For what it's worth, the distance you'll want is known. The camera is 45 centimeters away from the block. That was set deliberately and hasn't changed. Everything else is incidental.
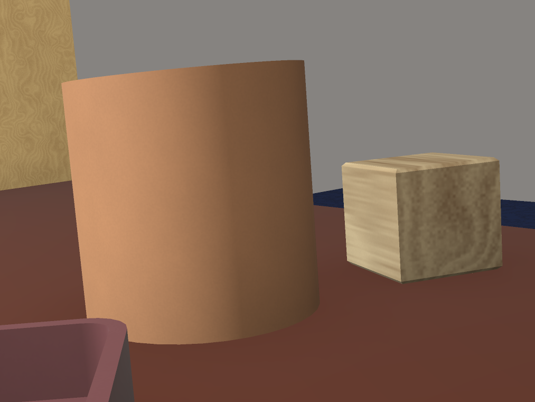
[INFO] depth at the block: 45 centimeters
